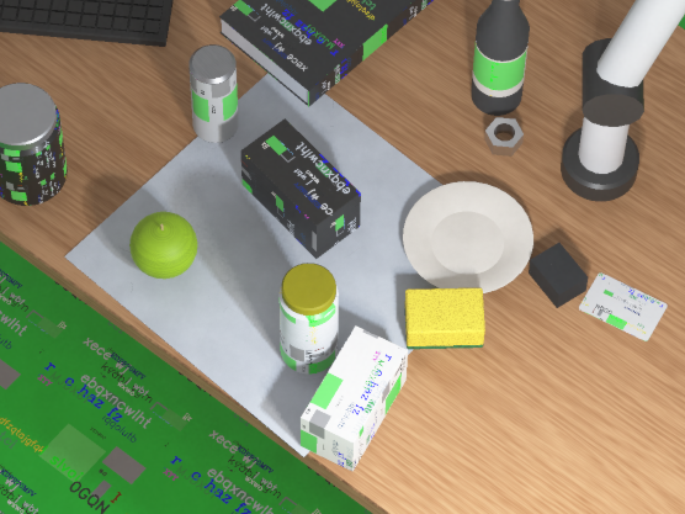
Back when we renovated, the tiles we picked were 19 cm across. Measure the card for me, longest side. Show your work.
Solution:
Distance ≈ 323.3 cm
Edges: (589, 290), (657, 323)
Size in pixels = √((657 - 589)² + (323 - 290)²) = 76 px
Focal length ≈ 2880 px
Actual size = distance · size in pixels / focal length = 323.3 · 76 / 2880 = 8.5 cm
